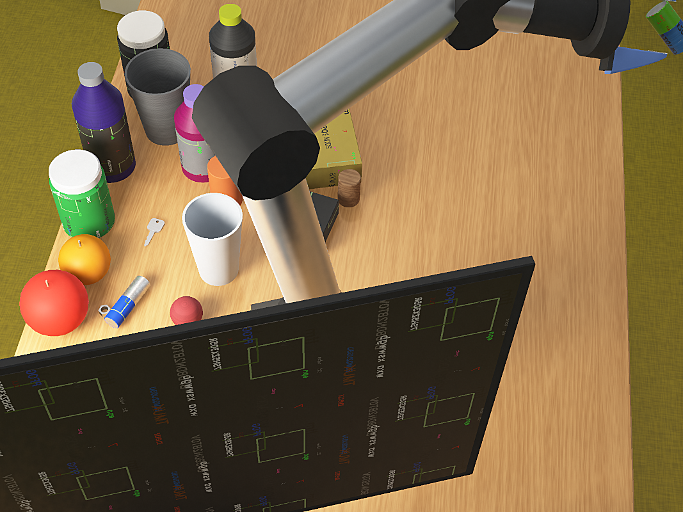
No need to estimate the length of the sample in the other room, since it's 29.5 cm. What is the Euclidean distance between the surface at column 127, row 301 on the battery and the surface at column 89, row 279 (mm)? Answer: 56 mm
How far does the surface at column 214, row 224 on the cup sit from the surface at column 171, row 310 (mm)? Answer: 121 mm
